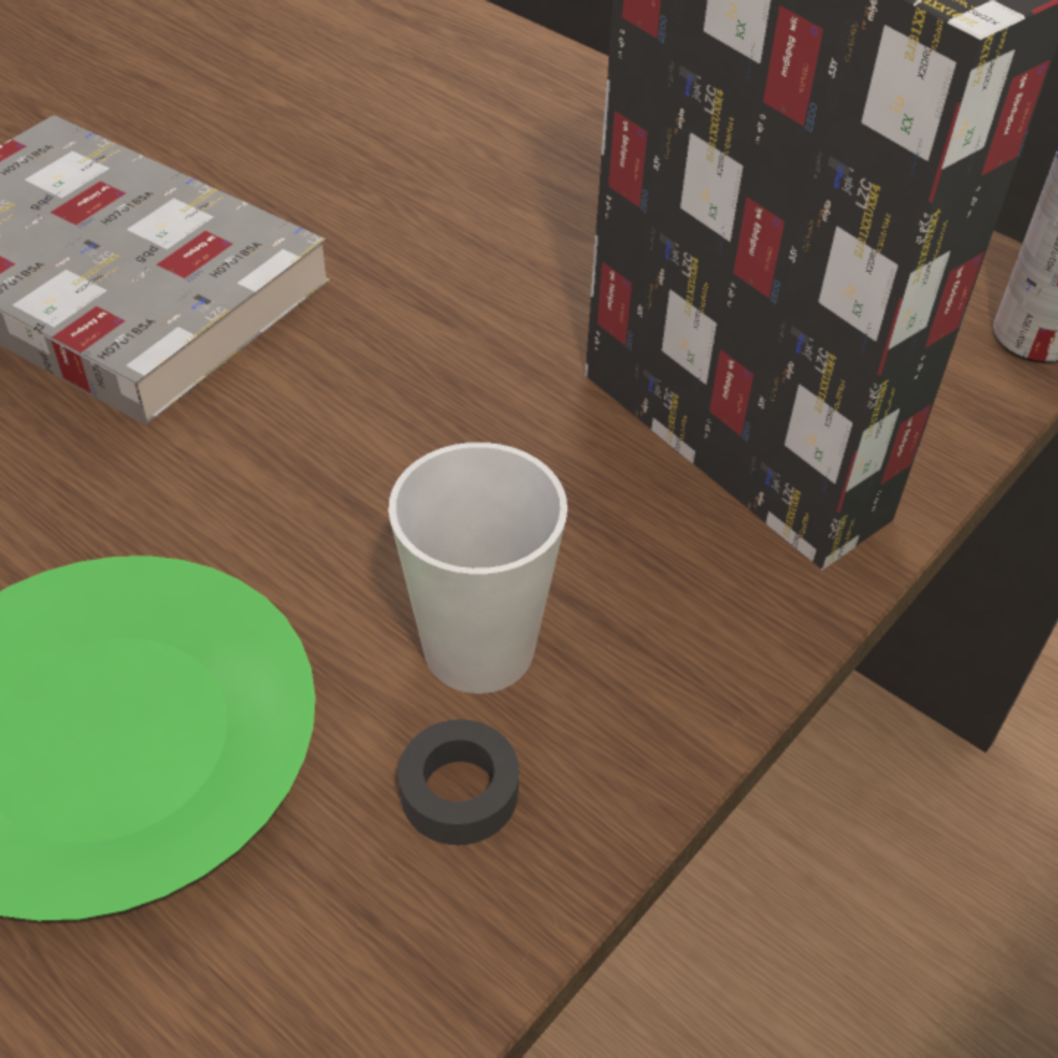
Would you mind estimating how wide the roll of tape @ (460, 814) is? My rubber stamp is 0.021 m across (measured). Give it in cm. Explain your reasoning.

Distance: about 58.8 cm
Edge pixels: (400, 782), (517, 782)
Size in the image = 517 - 400 = 117 px
Focal length: about 1320 px
Physical size = distance * size in the image / focal length = 58.8 * 117 / 1320 = 5.2 cm
